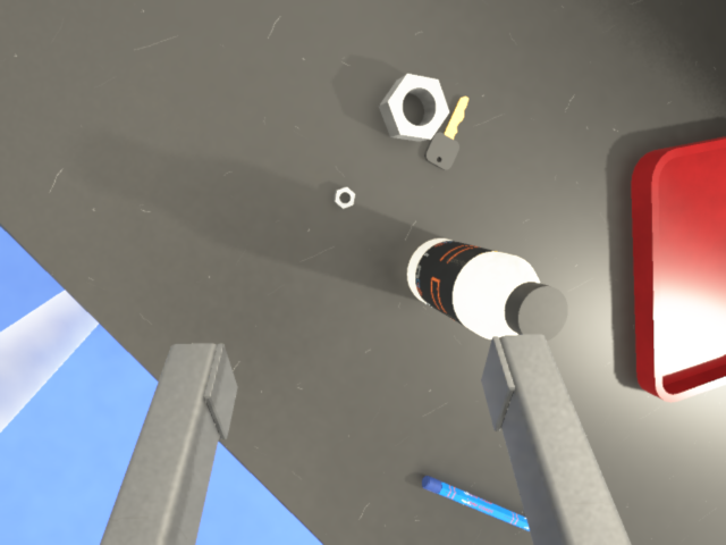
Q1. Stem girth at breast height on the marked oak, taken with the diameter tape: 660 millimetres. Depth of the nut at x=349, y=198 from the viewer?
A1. 325 millimetres.

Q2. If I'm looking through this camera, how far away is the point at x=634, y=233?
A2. 403 millimetres.

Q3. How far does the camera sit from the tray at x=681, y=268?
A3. 424 millimetres.

